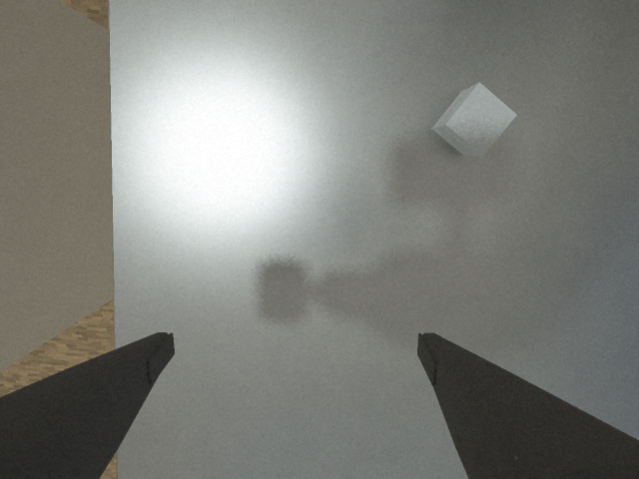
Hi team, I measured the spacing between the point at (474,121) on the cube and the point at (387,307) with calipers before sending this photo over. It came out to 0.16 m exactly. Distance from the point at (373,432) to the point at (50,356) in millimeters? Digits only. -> 1767
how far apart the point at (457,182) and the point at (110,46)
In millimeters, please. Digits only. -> 284
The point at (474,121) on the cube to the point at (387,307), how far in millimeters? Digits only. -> 160
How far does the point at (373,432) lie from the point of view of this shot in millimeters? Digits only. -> 350
